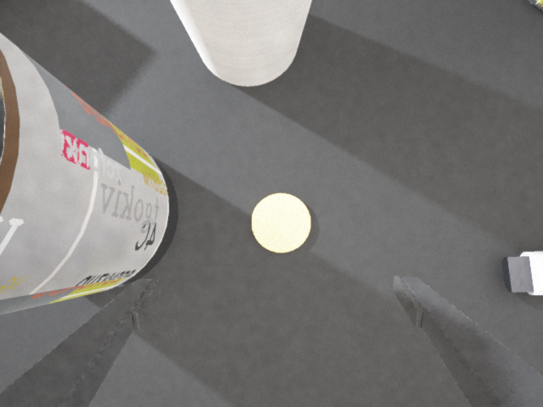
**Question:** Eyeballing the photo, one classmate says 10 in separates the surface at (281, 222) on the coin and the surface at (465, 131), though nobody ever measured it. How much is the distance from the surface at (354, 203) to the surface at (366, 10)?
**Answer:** Estimated: 3.6 in.

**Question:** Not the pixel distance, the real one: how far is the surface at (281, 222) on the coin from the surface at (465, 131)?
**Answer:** roughly 3.6 in

